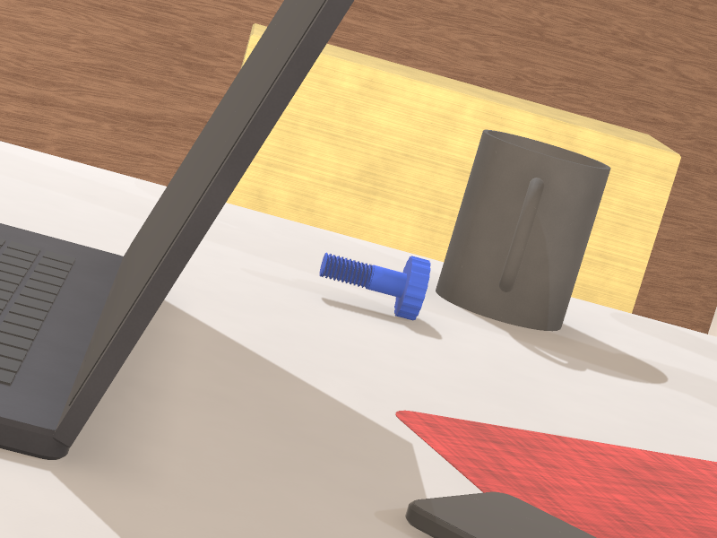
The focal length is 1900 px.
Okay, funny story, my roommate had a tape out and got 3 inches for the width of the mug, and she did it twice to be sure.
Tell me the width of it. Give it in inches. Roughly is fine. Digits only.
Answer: 3
